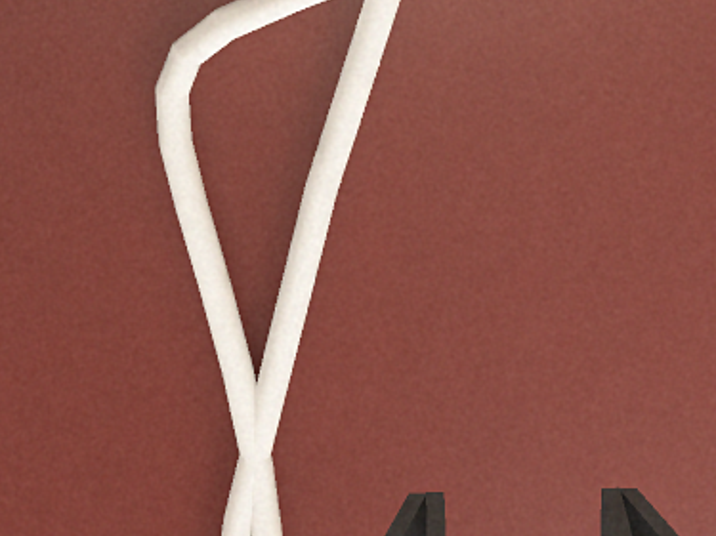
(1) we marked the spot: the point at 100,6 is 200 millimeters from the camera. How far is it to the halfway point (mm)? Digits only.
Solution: 100
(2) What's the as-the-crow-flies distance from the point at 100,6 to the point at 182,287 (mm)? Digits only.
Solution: 42
